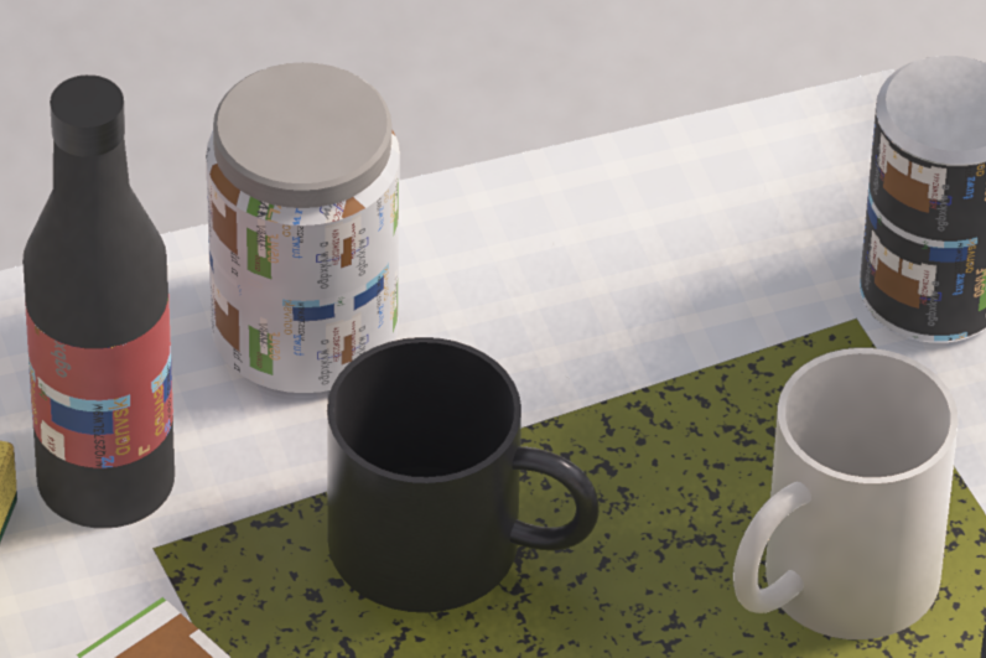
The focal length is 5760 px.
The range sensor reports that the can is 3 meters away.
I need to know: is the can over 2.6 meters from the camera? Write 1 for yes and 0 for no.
1

